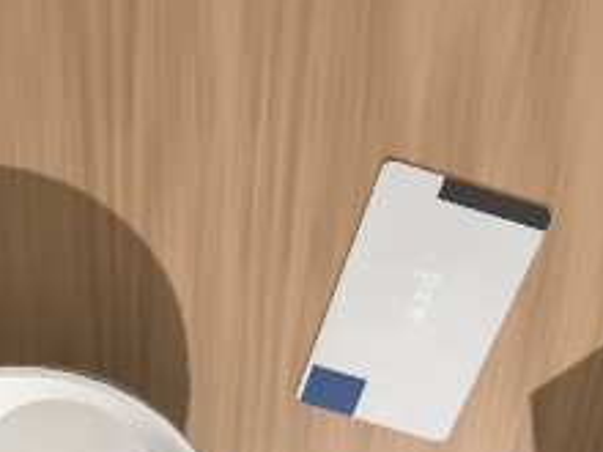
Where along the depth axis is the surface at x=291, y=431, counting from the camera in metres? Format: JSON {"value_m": 0.278}
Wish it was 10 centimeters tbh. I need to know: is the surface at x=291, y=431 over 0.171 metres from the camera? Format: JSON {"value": true}
